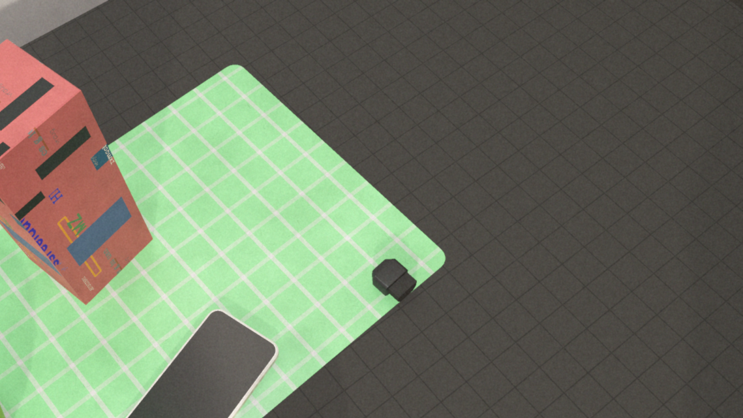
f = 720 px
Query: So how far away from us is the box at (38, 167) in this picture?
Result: ~465 millimetres.
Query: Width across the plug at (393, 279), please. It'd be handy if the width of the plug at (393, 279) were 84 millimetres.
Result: ~35 millimetres.
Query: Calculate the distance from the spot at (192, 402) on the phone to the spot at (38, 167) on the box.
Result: ~207 millimetres.
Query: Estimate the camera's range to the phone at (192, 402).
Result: ~556 millimetres.
